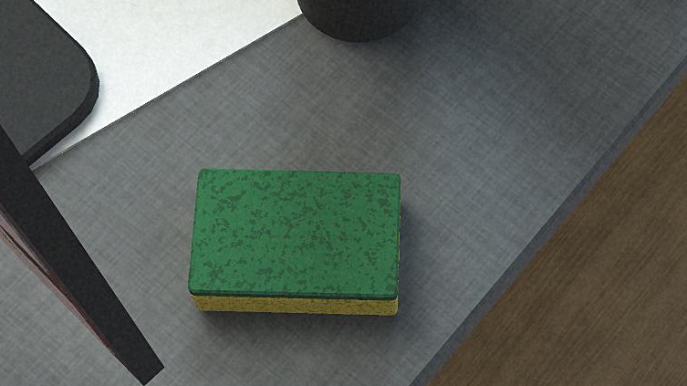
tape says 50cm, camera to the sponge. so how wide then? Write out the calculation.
Depth = 50.0 cm (given)
Opposite edges: (292, 312), (296, 171)
Apparent size = √((296 − 292)² + (312 − 171)²) = 141 px
Focal length ≈ 1200 px
Physical size = depth × apparent size ÷ focal length = 50.0 × 141 ÷ 1200 = 5.9 cm
